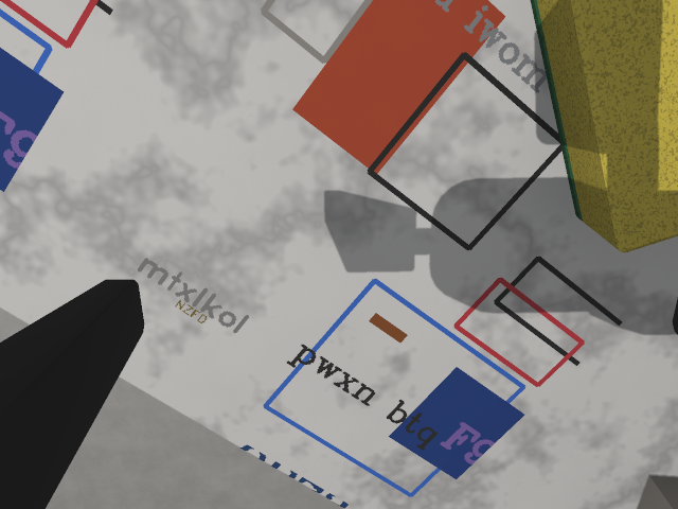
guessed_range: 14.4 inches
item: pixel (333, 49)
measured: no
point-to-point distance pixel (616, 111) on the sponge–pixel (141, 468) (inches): 46.4
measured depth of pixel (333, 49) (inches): 8.7
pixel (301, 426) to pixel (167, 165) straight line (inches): 5.3
